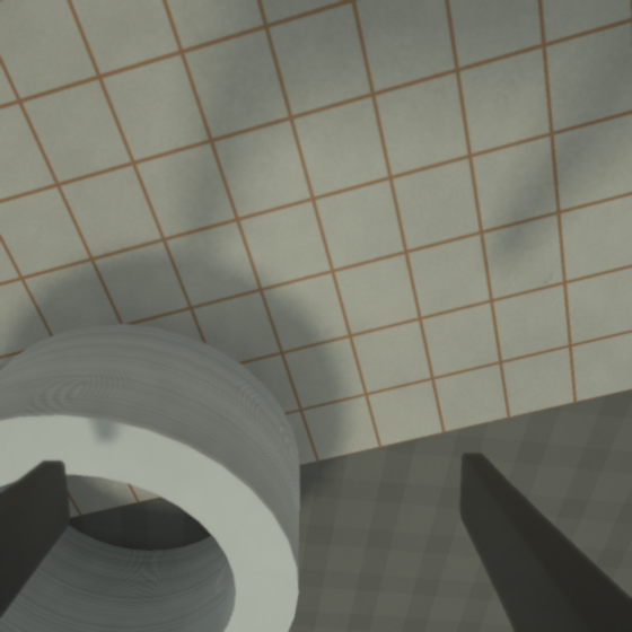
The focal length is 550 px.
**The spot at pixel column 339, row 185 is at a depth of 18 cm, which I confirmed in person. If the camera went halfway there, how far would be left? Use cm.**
That would be 9 cm.

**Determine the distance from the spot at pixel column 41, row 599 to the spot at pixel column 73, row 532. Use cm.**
I get 3.3 cm.

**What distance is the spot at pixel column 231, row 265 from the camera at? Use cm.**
19 cm from the camera.

